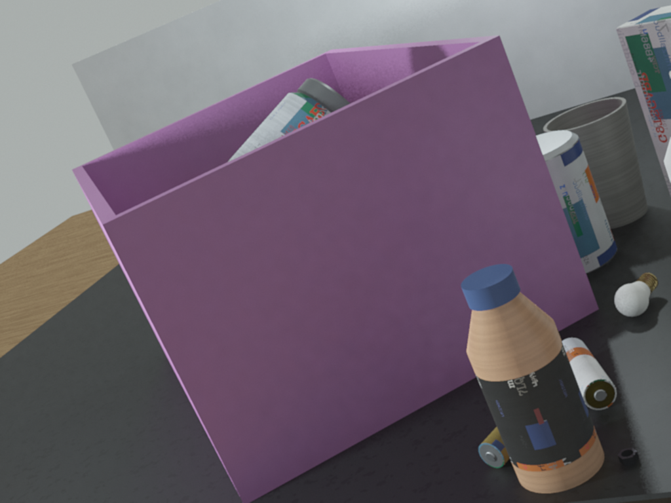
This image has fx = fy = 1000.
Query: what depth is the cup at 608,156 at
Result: about 86.2 cm
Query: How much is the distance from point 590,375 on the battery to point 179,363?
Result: about 26.6 cm
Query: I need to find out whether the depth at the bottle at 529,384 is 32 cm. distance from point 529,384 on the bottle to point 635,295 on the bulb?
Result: about 20.2 cm
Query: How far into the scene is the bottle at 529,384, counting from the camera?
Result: about 54.3 cm
